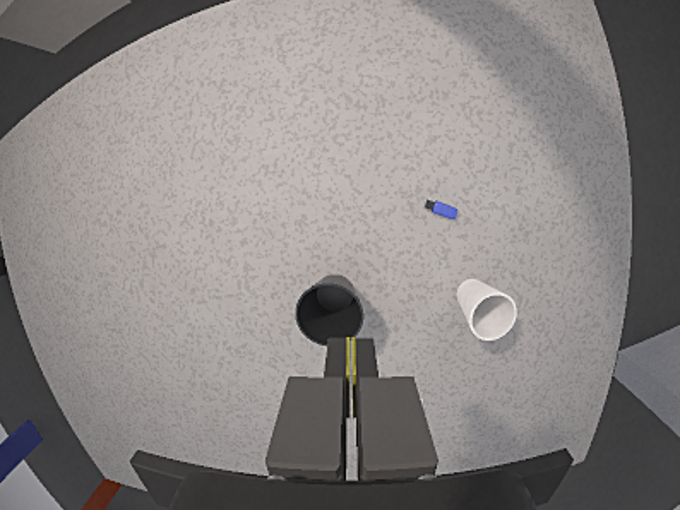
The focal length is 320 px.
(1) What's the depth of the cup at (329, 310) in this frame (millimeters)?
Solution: 465
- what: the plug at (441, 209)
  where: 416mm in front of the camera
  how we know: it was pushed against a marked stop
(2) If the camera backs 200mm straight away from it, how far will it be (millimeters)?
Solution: 616
